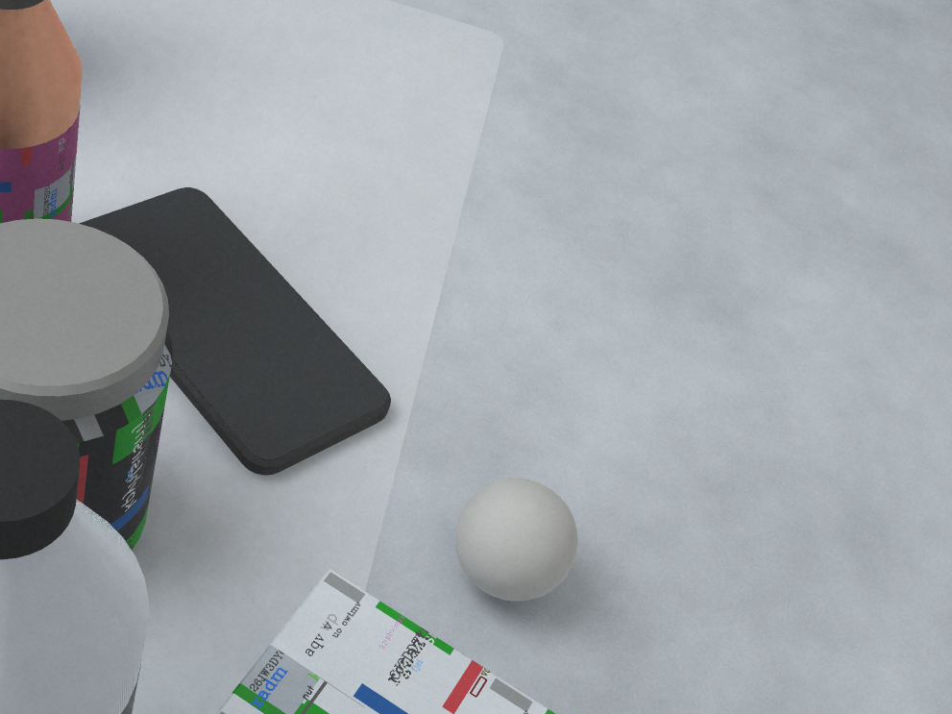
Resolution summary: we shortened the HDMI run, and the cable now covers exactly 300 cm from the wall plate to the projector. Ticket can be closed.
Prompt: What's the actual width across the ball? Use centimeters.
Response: 4.1 cm

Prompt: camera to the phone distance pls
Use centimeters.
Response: 54 cm

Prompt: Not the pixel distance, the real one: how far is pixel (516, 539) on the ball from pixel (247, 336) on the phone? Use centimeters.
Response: 14.1 cm

